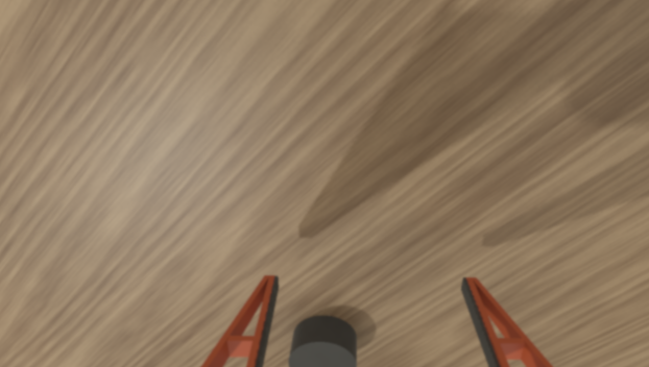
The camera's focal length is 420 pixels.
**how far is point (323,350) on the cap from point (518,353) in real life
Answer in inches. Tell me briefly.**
Just about 3 in.

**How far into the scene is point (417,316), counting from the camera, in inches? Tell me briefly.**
The camera is 6.8 in from point (417,316).

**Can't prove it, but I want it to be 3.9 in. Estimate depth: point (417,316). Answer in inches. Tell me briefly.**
6.8 in, roughly.

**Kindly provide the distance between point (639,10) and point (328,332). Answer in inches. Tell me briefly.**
Estimated: 5.8 in.

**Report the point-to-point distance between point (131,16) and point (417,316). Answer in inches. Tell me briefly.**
Estimated: 5.8 in.

